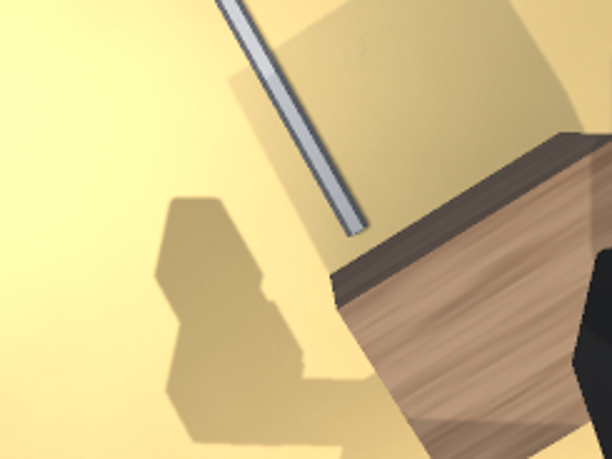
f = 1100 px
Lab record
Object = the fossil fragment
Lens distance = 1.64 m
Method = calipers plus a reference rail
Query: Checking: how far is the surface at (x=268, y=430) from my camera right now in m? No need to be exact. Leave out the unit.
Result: 0.22
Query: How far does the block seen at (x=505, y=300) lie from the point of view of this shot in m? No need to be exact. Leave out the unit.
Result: 0.18
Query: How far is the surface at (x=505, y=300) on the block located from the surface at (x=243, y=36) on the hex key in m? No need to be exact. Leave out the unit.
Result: 0.07
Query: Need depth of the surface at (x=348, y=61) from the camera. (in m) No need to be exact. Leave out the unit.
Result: 0.22
